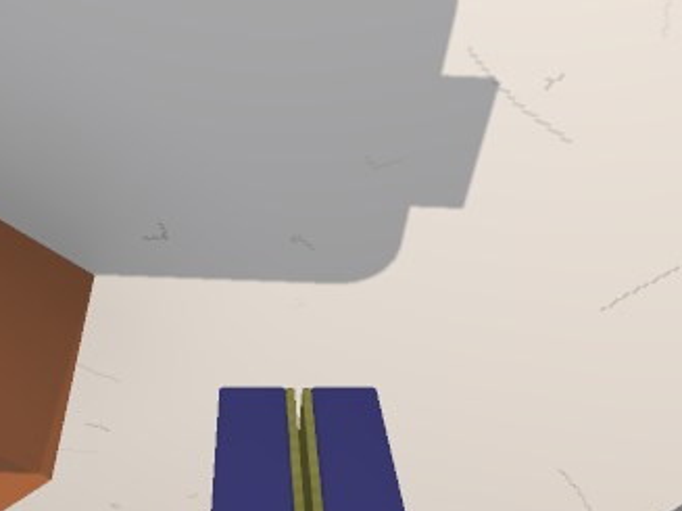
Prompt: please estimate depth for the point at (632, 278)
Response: 17.4 cm.

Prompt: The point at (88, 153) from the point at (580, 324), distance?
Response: 10.2 cm.

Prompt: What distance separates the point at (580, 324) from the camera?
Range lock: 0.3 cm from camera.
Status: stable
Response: That 0.3 cm doesn't fit this picture. I'd estimate 18.3 cm.

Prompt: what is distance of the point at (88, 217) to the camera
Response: 15.6 cm.

